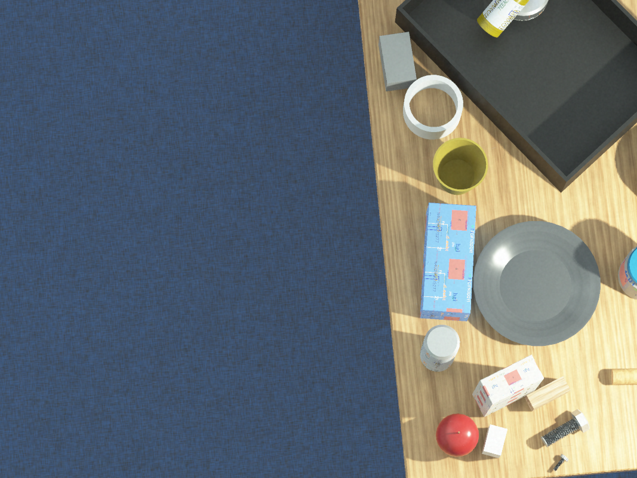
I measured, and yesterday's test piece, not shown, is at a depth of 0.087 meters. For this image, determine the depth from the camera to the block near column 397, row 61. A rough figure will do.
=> 3.5 meters
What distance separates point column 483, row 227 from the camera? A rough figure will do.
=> 3.5 meters
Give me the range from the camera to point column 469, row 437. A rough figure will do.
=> 3.3 meters
